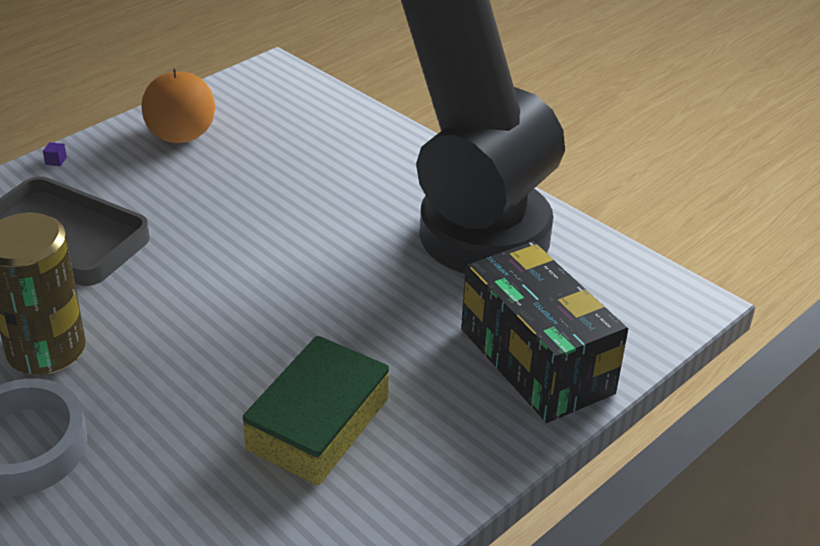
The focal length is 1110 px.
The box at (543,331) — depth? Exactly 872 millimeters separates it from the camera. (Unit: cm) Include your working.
Distance from the camera = 87.2 cm (given)
No estimate is needed, so the answer is 87.2 cm.
